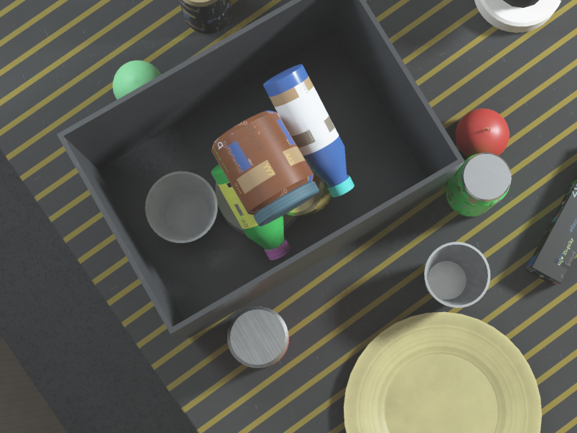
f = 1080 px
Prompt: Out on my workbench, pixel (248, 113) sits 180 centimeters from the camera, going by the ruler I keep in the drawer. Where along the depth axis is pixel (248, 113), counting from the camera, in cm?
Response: 180 centimeters

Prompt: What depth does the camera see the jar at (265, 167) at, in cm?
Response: 149.6 centimeters

